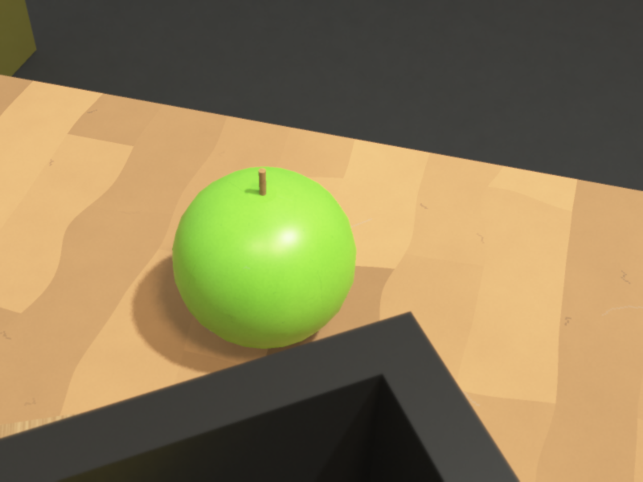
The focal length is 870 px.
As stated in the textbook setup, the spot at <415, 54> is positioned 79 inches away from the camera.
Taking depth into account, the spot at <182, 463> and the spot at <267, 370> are 1.1 inches apart.
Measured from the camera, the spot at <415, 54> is 79 inches away.
